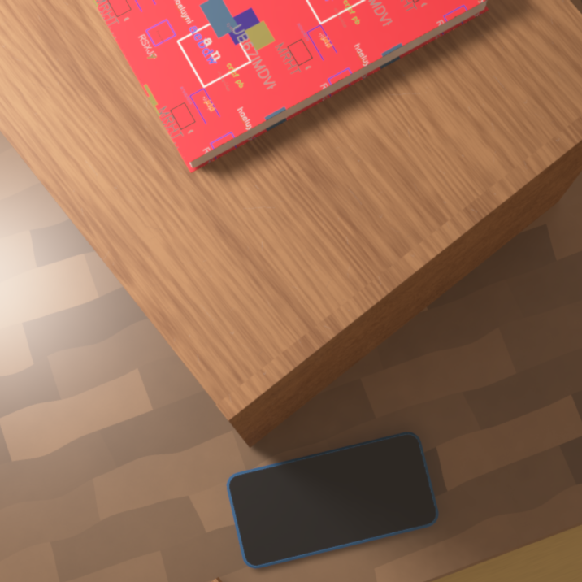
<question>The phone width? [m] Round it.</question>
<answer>Around 0.07 m across.</answer>
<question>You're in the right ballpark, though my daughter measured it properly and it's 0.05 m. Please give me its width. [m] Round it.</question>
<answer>0.05 m</answer>
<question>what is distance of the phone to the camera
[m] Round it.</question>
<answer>0.78 m from the camera.</answer>
